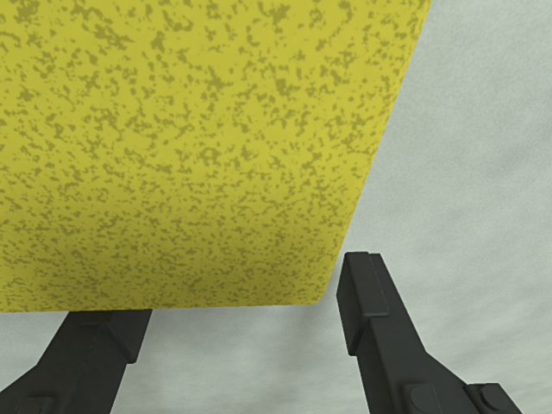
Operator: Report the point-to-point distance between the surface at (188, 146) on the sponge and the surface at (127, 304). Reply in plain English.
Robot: I get 41 millimetres.
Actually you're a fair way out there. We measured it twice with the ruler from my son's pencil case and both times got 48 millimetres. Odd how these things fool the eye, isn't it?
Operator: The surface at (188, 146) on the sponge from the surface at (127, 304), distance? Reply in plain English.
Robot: It's 48 millimetres, as stated.
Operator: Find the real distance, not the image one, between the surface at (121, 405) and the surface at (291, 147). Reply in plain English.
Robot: I get 282 millimetres.
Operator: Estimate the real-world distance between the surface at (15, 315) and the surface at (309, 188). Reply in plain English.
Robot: I get 173 millimetres.
